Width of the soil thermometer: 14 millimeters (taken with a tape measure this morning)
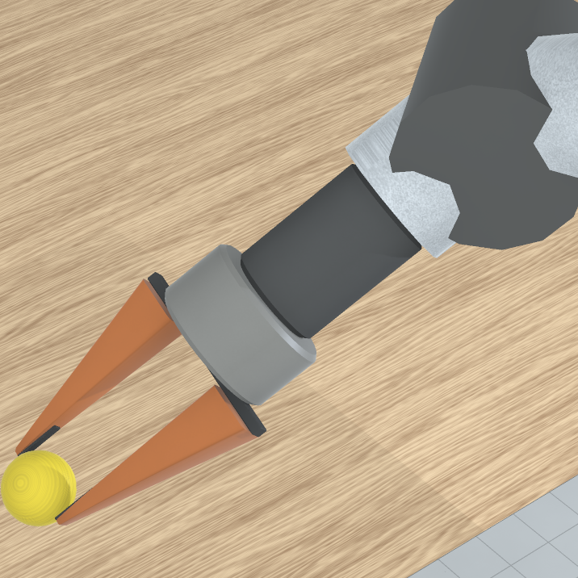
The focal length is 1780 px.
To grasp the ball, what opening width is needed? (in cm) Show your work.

Depth ≈ 92.4 cm
Edge pixels: (10, 463), (63, 510)
Apparent size = √((63 - 10)² + (510 - 463)²) = 71 px
Actual size = depth × apparent size / focal length = 92.4 × 71 / 1780 = 3.7 cm
